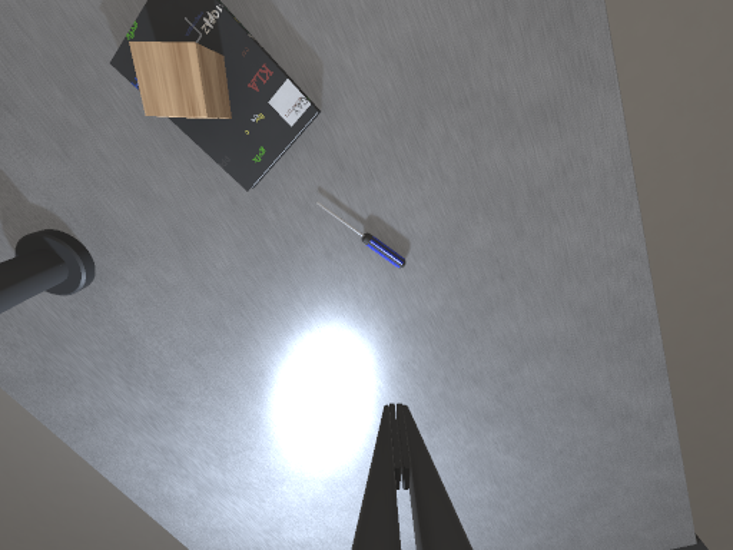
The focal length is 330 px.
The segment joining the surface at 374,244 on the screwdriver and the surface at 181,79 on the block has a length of 25.4 cm.
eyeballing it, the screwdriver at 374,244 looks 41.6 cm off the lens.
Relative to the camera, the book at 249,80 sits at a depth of 34.7 cm.
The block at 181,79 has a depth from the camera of 29.7 cm.
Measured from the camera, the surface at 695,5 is 80.8 cm away.
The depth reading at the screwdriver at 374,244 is 42.1 cm.
